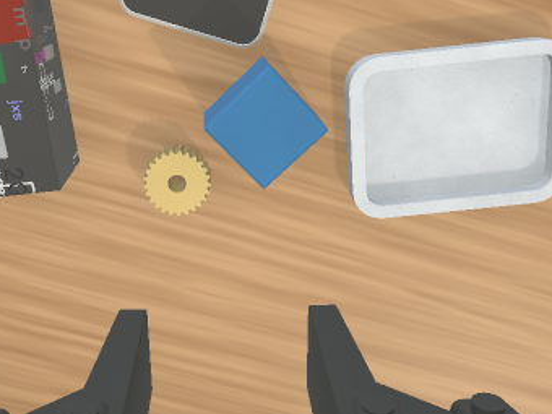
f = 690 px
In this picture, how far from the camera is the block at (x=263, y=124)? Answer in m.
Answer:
~0.305 metres
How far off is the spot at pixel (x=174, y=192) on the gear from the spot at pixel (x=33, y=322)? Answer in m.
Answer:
~0.113 metres
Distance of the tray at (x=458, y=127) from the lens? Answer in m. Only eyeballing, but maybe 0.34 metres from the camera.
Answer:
~0.352 metres
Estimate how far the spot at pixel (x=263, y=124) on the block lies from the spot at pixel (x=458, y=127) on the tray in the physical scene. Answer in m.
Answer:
~0.106 metres
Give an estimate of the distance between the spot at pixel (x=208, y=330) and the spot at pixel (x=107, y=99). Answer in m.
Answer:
~0.137 metres
